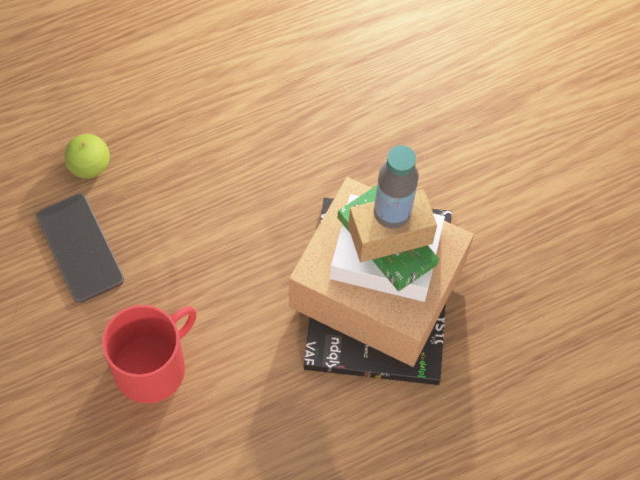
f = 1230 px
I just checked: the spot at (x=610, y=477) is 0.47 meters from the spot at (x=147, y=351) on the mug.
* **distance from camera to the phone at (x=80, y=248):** 1.28 meters
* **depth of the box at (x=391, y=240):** 1.11 meters
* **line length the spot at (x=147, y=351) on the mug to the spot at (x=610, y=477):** 0.47 meters
